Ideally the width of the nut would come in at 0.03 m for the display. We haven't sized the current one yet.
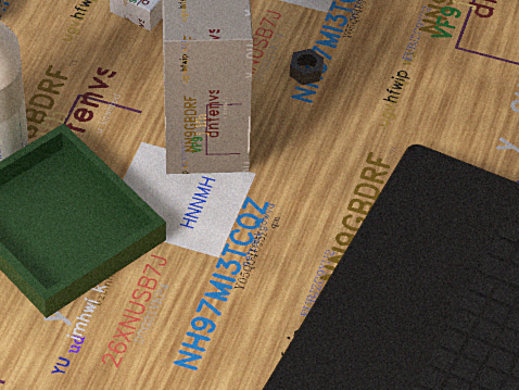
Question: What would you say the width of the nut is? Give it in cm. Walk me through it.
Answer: Distance ~ 167.0 cm
Edge pixels: (290, 65), (322, 68)
Size in the image = sqrt((322 - 290)**2 + (68 - 65)**2) = 32 px
Focal length ~ 2030 px
True size = distance * size in the image / focal length = 167.0 * 32 / 2030 = 2.6 cm
